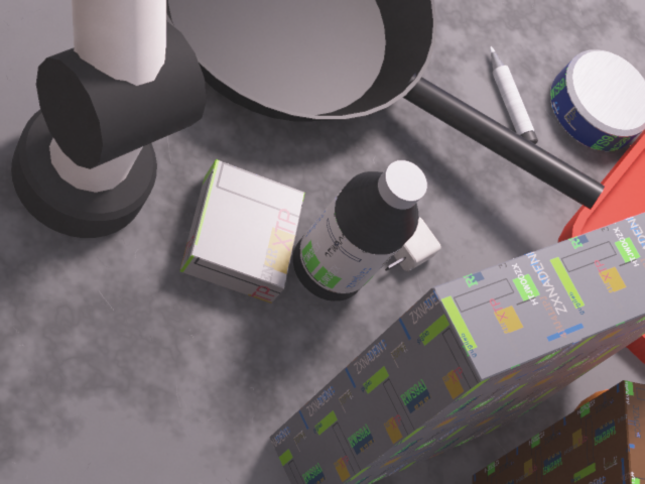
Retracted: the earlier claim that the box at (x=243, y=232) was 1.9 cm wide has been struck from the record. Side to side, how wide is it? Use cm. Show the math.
Distance ≈ 100.3 cm
Edges: (195, 215), (292, 247)
Apparent size = sqrt((292 - 195)^2 + (247 - 215)^2) = 102 px
Focal length ≈ 1400 px
Actual size = distance * apparent size / focal length = 100.3 * 102 / 1400 = 7.3 cm
